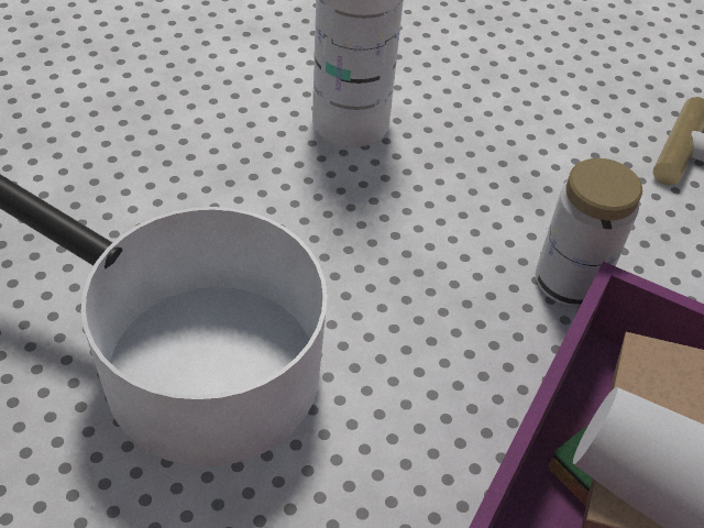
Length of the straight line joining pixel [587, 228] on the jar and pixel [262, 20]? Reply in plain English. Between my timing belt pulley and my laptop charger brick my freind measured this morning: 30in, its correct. Measured in 3D, the distance from pixel [587, 228] on the jar to pixel [262, 20] is 18.8in.
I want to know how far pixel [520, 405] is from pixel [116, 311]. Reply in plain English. The segment joining pixel [520, 405] and pixel [116, 311] has a length of 12.6in.
